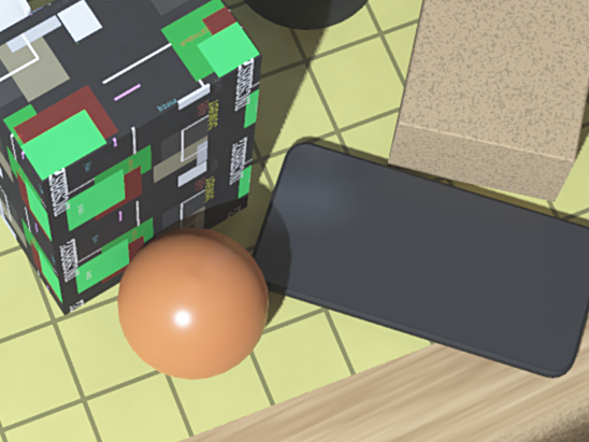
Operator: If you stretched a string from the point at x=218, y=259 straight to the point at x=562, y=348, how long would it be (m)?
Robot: 0.167
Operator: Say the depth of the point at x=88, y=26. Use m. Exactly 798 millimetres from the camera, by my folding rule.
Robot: 0.798
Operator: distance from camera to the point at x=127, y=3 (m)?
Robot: 0.802
